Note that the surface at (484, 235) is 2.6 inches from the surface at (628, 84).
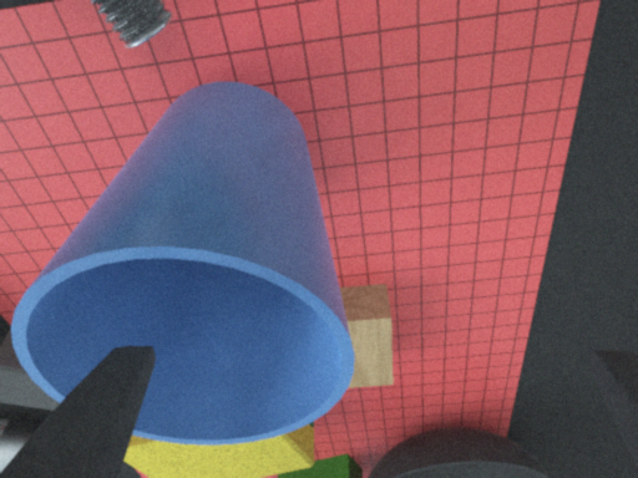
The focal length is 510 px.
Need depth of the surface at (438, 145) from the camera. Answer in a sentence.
The camera is 6.4 inches from the surface at (438, 145).
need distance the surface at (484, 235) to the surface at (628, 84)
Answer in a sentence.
The answer is 2.6 inches.
